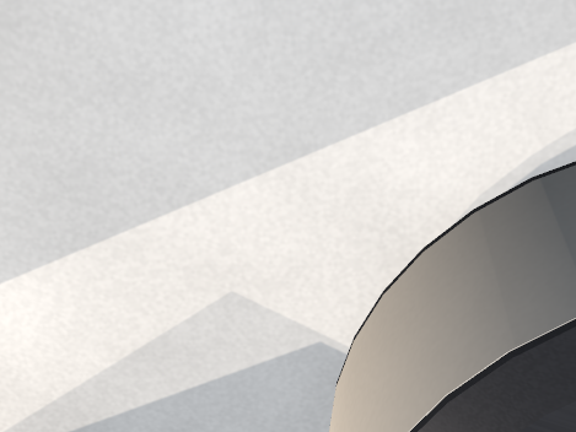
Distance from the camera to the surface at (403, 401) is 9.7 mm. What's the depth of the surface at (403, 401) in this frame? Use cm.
About 9.7 cm, going by the photo. Is 9.7 mm a typo?

